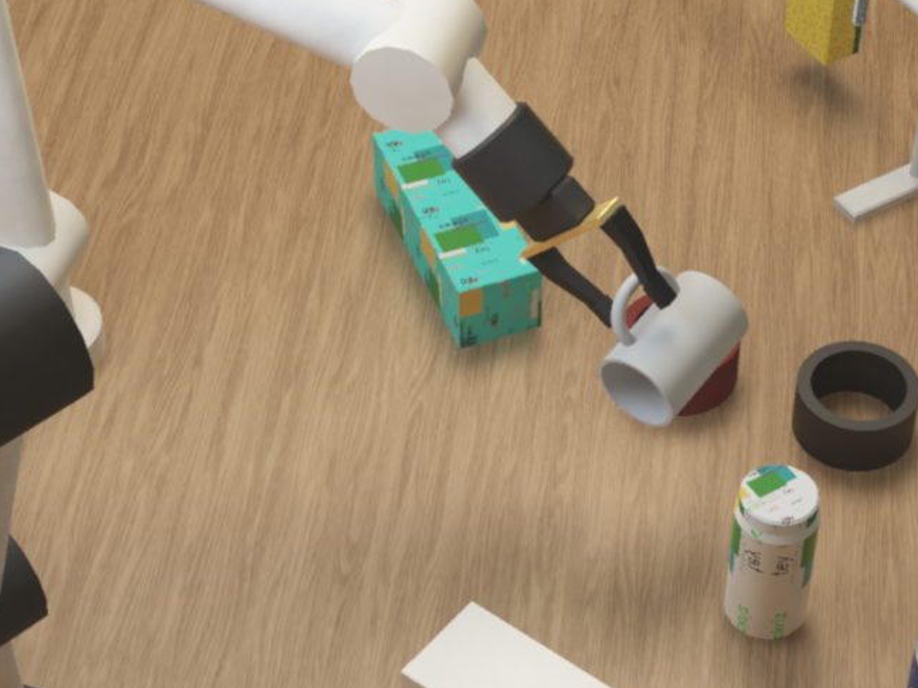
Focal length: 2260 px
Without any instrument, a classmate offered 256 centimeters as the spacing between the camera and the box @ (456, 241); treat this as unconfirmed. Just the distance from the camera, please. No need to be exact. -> 185 centimeters.
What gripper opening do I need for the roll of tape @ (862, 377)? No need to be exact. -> 9 centimeters.
